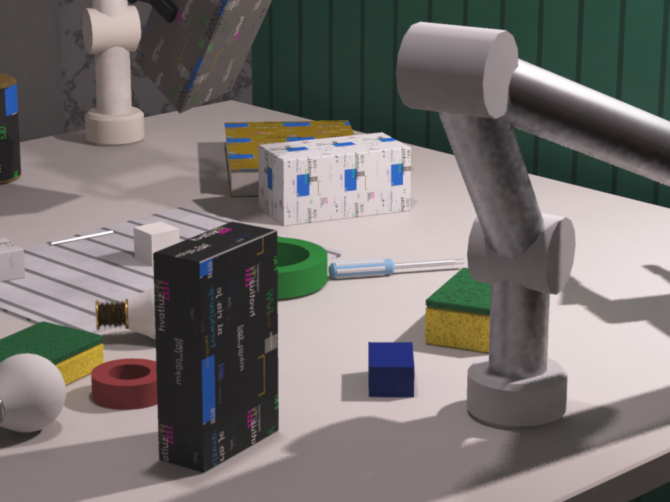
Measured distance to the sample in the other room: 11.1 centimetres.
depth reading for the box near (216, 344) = 123.7 centimetres
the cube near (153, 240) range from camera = 167.2 centimetres
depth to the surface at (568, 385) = 140.7 centimetres
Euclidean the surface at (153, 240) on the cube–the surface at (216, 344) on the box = 44.9 centimetres
